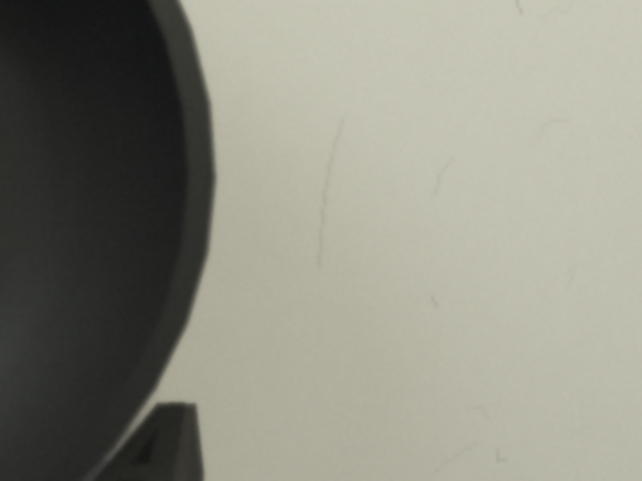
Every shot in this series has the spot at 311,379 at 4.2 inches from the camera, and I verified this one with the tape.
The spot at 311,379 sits 4.2 inches from the camera.
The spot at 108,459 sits 4 inches from the camera.
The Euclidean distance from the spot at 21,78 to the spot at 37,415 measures 1.3 inches.
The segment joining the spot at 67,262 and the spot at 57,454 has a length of 0.8 inches.
